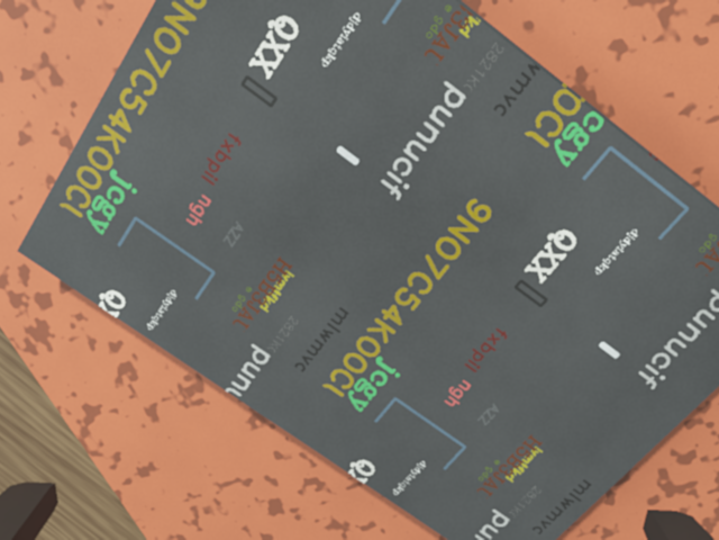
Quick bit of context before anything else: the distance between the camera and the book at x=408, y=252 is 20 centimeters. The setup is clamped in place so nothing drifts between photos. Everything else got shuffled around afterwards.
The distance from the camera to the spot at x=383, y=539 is 26 centimeters.
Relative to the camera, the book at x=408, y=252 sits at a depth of 20 centimeters.
